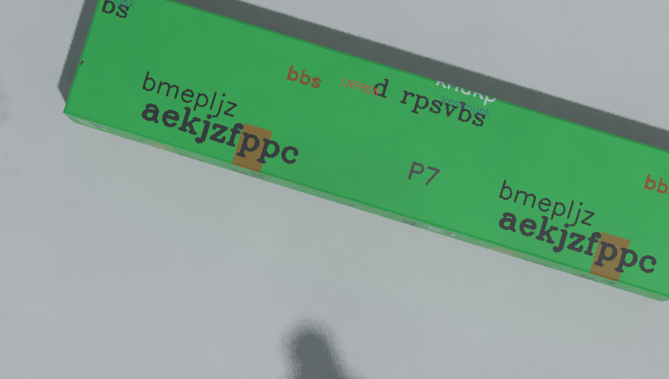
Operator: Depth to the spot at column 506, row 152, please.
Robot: about 86.4 cm
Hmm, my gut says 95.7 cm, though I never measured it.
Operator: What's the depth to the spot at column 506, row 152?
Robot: about 86.4 cm
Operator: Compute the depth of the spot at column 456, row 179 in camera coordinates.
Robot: about 86.3 cm
